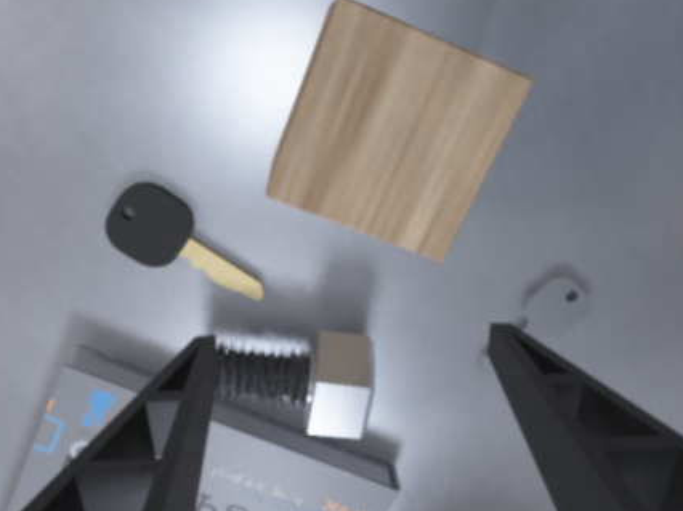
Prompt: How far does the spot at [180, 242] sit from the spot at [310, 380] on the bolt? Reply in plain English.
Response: It's about 2.3 inches.

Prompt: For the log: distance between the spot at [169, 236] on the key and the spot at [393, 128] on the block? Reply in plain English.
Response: Roughly 3.3 inches in a straight line.

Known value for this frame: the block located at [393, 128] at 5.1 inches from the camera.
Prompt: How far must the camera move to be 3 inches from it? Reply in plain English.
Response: That would be 2.1 inches.

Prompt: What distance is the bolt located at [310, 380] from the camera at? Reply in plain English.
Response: The camera is 7 inches from the bolt located at [310, 380].

